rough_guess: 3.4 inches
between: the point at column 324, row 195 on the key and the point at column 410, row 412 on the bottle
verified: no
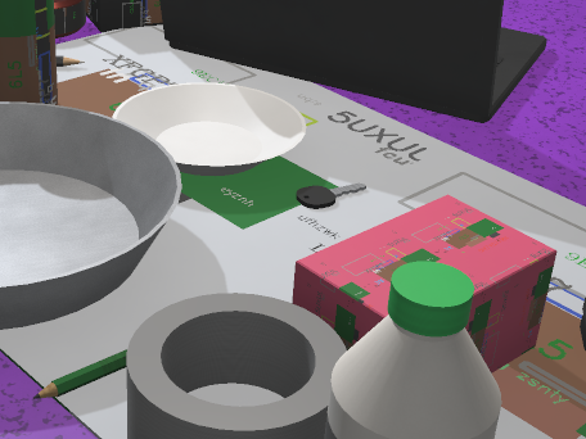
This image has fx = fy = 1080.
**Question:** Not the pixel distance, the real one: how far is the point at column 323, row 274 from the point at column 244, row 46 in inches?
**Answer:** 17.3 inches

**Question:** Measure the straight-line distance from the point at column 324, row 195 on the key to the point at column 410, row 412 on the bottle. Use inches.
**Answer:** 15.2 inches

